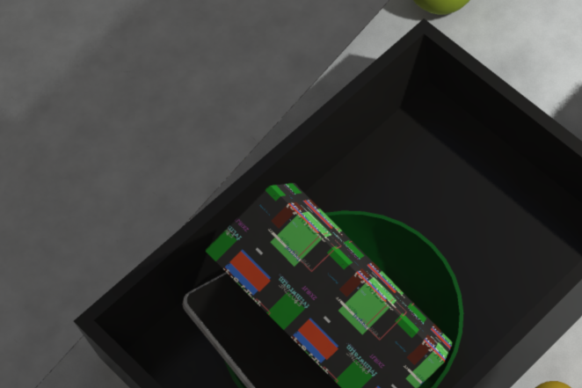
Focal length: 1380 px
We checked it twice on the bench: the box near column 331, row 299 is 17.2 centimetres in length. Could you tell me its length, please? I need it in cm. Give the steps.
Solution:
Real size = 17.2 cm, as given
Answer: 17.2 cm
